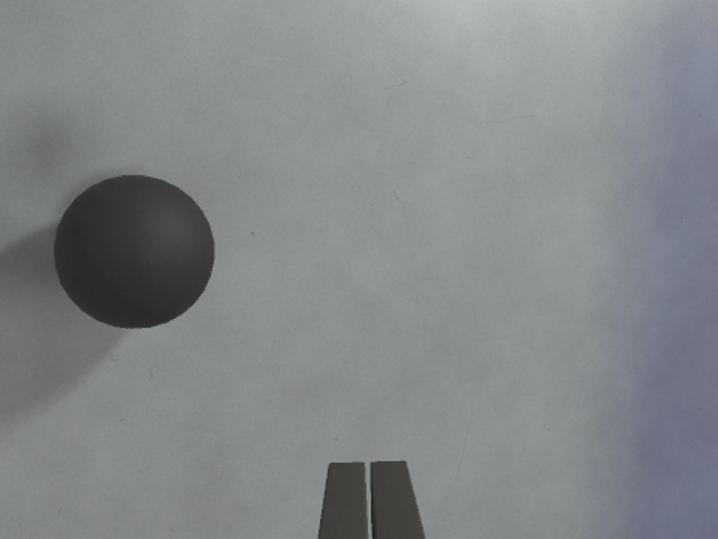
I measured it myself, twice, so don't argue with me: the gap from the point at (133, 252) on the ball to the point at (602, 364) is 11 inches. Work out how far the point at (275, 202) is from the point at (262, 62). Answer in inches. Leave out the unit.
2.4

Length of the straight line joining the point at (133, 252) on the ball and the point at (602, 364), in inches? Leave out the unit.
11

